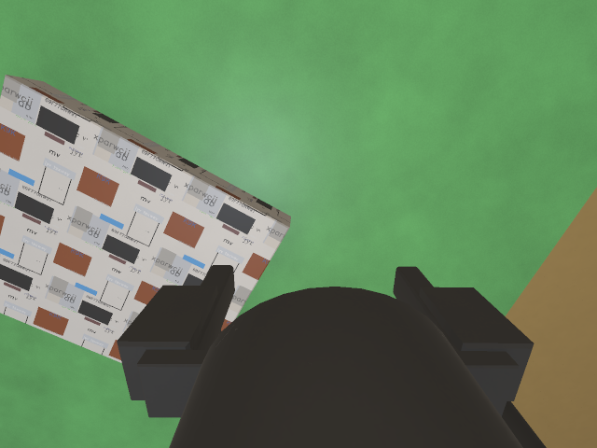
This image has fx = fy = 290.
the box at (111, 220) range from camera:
0.179 m
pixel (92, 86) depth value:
0.178 m
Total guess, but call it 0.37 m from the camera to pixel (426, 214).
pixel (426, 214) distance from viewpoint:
0.202 m
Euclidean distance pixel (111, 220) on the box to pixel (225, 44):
0.128 m
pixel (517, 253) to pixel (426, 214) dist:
0.077 m
